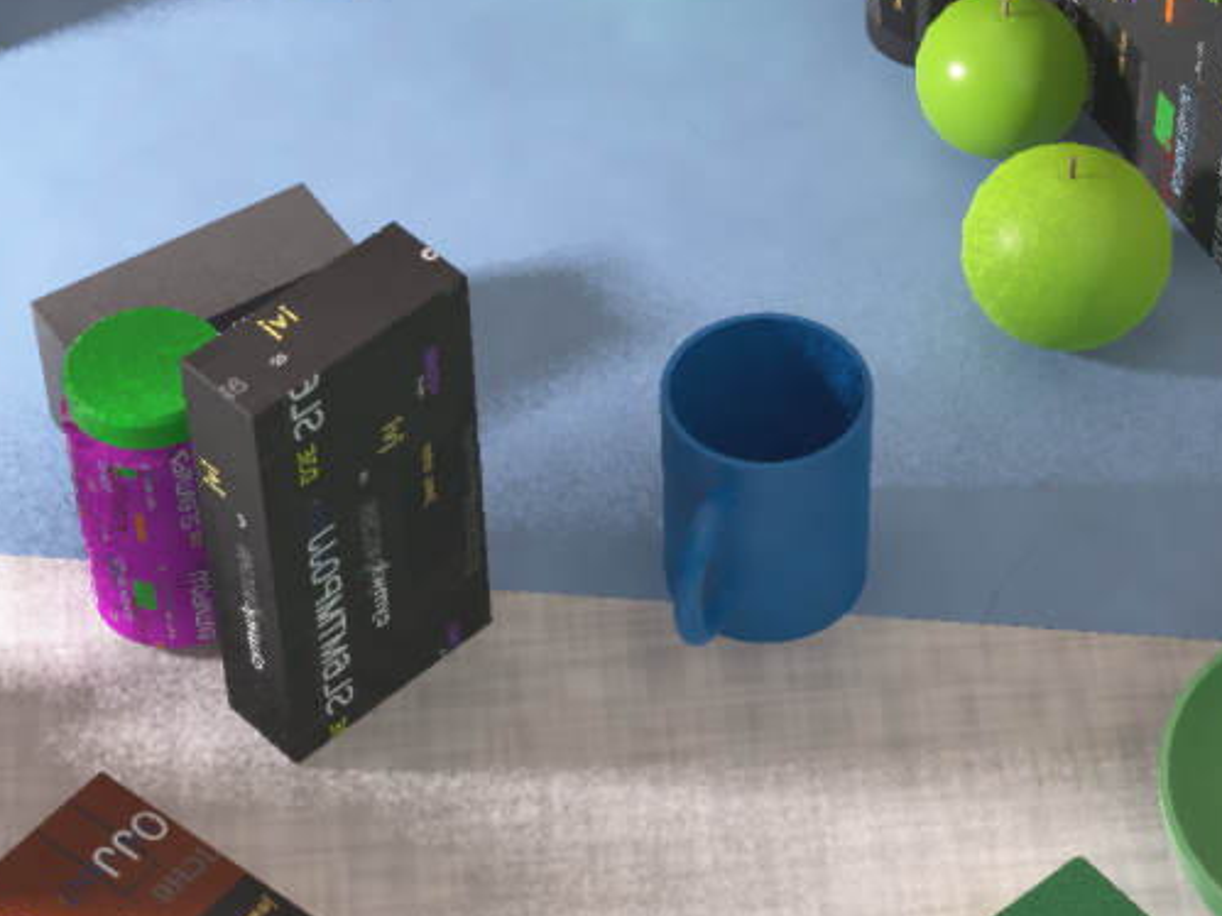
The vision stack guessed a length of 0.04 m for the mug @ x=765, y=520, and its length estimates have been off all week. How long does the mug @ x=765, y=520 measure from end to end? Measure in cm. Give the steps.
Depth ≈ 146.8 cm
Endpoints: (767, 314), (767, 642)
Apparent span = 642 − 314 = 328 px
Focal length ≈ 4080 px
Actual span = depth × apparent span ÷ focal length = 146.8 × 328 ÷ 4080 = 11.8 cm
